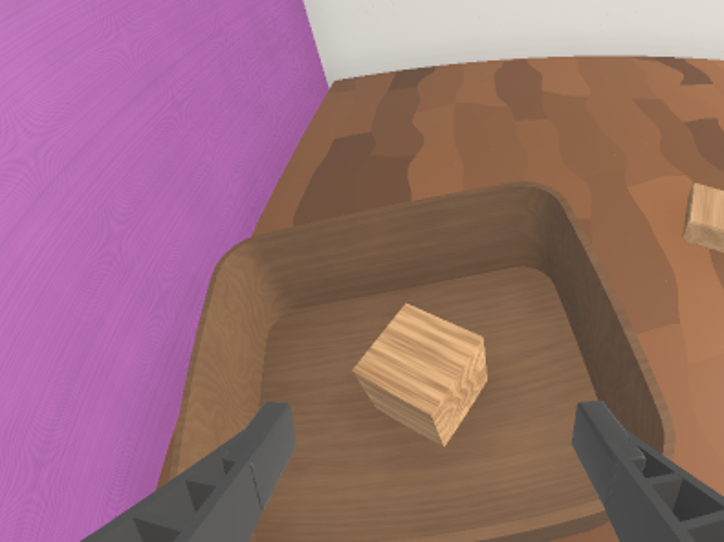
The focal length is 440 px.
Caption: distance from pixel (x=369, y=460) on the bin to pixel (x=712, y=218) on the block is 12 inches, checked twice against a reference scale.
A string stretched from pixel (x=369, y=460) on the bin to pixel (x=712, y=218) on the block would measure 12 inches.
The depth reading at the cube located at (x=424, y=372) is 8 inches.
